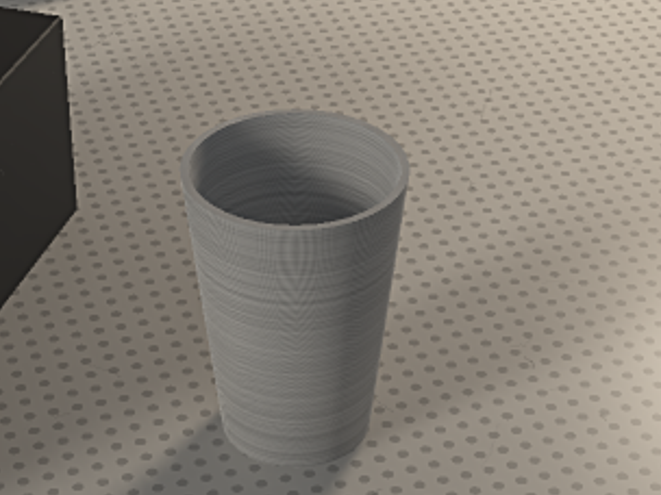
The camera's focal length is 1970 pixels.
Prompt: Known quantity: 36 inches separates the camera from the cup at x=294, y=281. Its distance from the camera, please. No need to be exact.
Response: 36 inches.

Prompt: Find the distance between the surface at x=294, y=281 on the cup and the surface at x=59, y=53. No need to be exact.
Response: Approximately 11 inches.

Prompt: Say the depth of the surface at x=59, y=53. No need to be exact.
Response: Approximately 44 inches.

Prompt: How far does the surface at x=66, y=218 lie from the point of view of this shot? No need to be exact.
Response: Approximately 46 inches.

